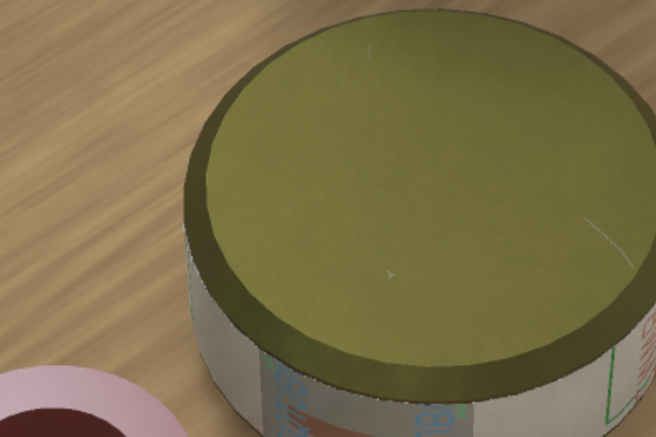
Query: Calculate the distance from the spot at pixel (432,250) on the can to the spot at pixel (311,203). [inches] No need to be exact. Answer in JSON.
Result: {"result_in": 1}
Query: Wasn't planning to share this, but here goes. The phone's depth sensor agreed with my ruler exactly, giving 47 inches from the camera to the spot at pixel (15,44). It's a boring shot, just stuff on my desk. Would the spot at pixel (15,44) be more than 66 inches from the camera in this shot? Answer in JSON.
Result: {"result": false}
